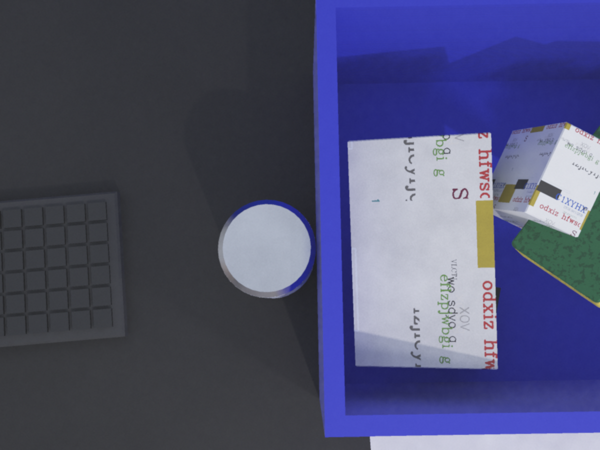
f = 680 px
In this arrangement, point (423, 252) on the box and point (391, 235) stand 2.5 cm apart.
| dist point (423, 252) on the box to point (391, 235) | 2.5 cm |
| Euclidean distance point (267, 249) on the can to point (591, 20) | 28.5 cm |
